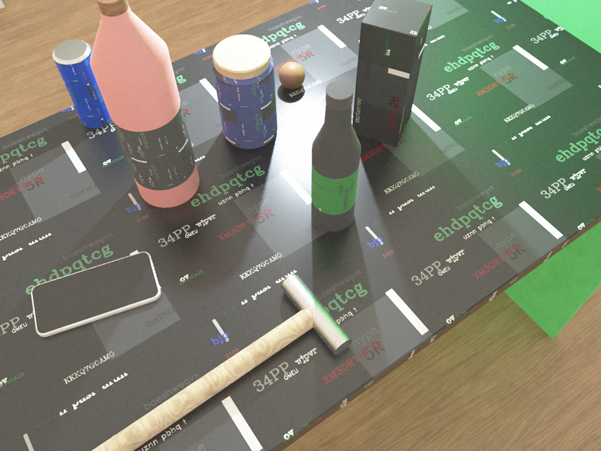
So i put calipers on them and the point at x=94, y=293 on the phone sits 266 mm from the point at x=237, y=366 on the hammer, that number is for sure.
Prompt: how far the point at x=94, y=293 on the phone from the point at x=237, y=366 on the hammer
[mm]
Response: 266 mm.

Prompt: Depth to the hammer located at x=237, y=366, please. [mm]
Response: 824 mm.

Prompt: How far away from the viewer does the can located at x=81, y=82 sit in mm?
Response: 1030 mm.

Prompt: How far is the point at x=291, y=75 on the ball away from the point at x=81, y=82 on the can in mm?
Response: 387 mm.

